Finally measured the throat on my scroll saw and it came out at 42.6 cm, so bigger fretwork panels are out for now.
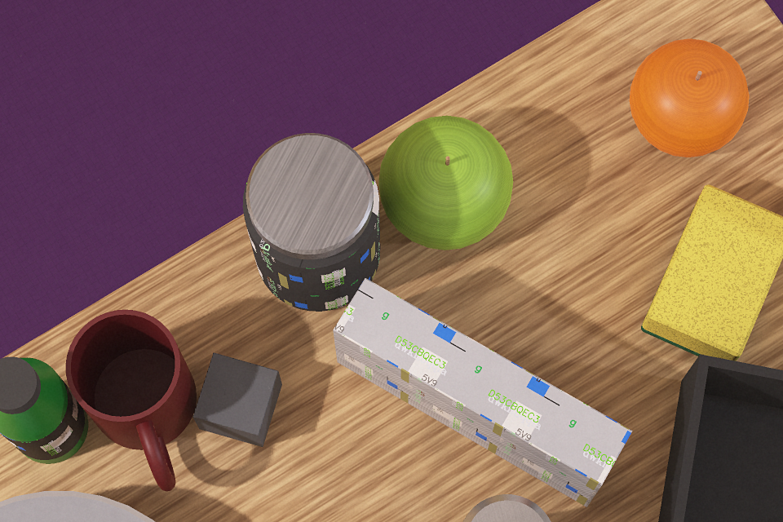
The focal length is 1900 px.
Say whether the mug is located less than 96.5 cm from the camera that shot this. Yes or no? No.
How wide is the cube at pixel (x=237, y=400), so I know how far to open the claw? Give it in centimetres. About 4.6 cm.
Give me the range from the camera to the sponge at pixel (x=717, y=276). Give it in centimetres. The sponge at pixel (x=717, y=276) sits about 116.6 cm away.
